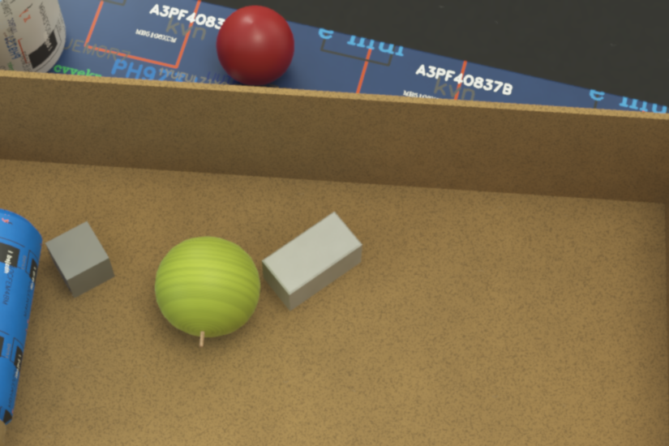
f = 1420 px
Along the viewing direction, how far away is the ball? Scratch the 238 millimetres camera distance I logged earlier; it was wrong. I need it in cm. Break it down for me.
Actual size ≈ 5.5 cm
Edge pixels: (227, 18), (283, 73)
Apparent size = √((283 - 227)² + (73 - 18)²) = 78 px
Distance = focal length × actual size / apparent size = 1420 × 5.5 / 78 = 100.1 cm
